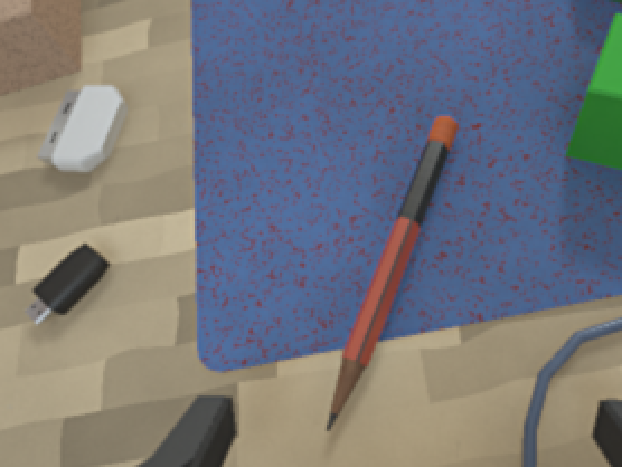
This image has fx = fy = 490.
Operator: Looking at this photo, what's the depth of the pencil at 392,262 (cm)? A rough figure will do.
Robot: 15 cm.
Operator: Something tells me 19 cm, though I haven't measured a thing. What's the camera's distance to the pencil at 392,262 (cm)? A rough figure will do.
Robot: 15 cm.
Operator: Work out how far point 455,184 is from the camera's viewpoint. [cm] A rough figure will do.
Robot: 16 cm.
